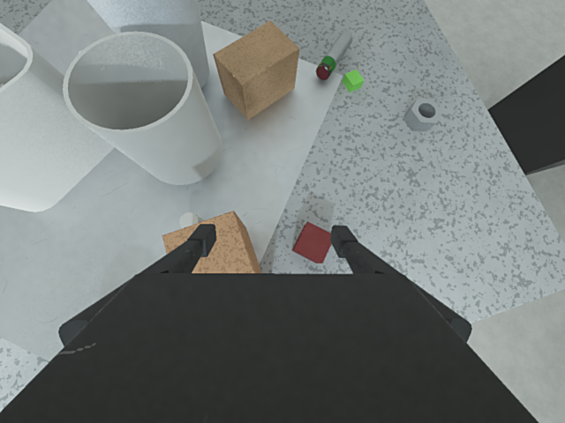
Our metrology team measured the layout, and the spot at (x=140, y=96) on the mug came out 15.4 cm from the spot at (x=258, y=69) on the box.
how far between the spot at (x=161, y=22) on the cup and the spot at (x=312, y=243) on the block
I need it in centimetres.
29.8 cm.
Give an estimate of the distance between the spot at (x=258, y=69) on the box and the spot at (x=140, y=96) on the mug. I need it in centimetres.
15.4 cm.
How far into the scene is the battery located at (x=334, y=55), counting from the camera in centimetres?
34.3 cm.
